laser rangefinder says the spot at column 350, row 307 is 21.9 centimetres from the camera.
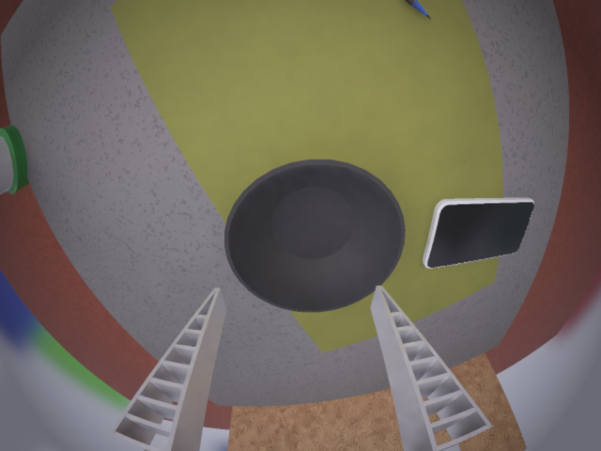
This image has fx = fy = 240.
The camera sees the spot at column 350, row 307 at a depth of 21.9 centimetres.
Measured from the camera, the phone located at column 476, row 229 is 17 centimetres away.
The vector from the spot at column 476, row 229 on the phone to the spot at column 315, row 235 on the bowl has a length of 14.5 centimetres.
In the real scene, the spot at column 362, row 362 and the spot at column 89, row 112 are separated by 40.6 centimetres, point to point.
